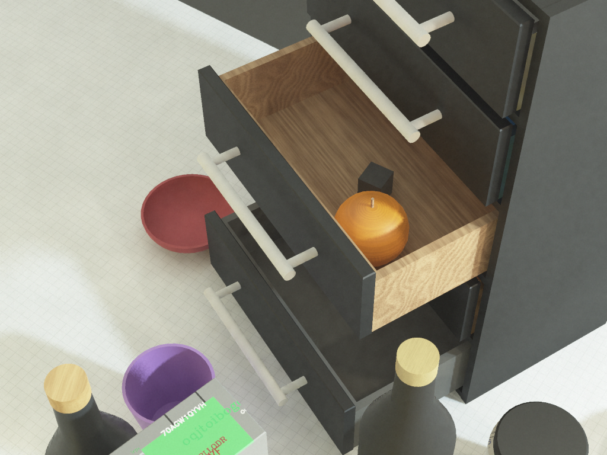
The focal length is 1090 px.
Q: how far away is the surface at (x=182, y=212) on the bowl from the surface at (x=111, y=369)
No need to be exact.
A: 21 centimeters
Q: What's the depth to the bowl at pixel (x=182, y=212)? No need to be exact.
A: 122 centimeters
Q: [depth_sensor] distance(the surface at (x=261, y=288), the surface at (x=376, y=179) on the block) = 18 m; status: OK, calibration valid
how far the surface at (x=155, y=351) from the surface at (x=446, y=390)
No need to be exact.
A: 29 centimeters
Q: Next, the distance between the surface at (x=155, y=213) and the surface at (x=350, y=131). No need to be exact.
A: 29 centimeters
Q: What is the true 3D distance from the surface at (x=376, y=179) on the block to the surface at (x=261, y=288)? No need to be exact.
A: About 18 centimeters, going by the photo. Is 18 m a typo?
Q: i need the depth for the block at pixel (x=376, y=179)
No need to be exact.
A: 94 centimeters
